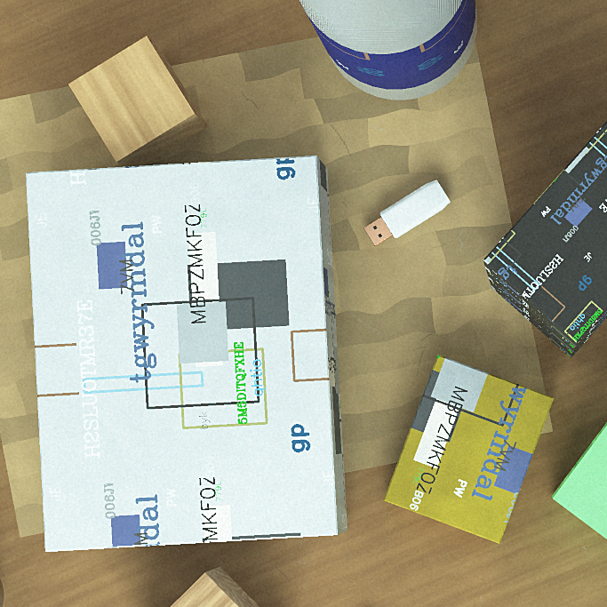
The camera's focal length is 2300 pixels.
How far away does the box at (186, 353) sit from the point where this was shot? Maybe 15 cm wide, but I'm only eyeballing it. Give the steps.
True span ≈ 16.1 cm
Edges: (35, 361), (336, 345)
Span in the image = √((336 - 35)² + (361 - 345)²) = 301 px
Depth = focal length × true span / span in the image = 2300 × 16.1 / 301 = 123.0 cm
